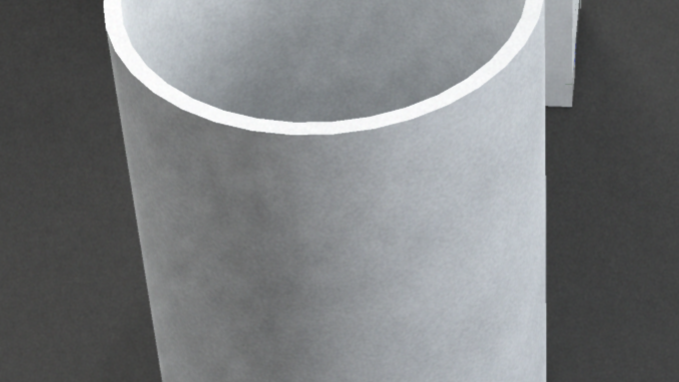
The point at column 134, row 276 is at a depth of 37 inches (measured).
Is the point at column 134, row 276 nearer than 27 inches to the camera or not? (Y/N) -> N
